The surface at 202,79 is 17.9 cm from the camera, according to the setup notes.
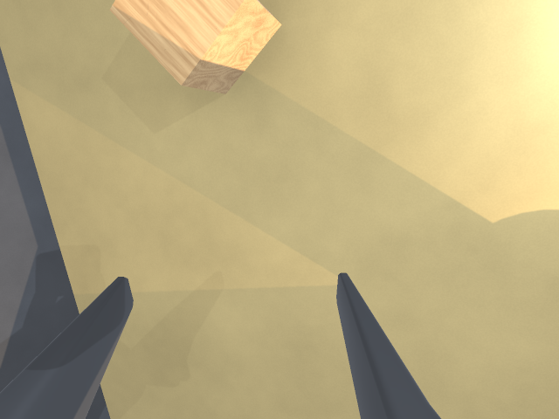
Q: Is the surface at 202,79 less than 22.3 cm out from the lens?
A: yep
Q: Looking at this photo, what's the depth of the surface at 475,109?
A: about 18.1 cm
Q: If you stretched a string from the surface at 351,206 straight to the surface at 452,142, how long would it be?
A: about 6.4 cm
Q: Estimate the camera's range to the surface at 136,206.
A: about 25.3 cm
